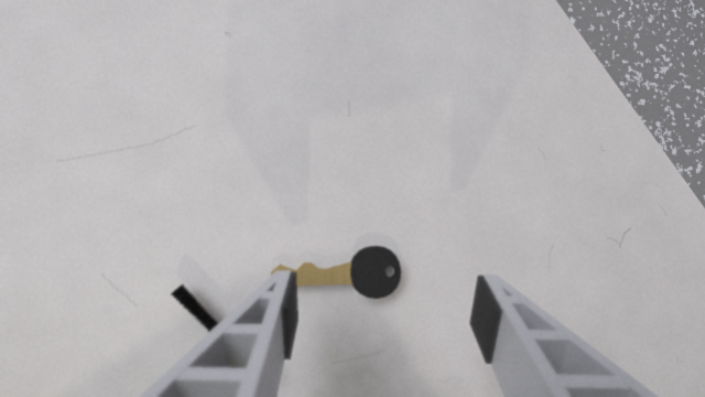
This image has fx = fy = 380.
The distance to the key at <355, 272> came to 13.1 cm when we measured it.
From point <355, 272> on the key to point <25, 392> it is 10.5 cm.
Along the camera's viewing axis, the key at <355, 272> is 13.1 cm out.
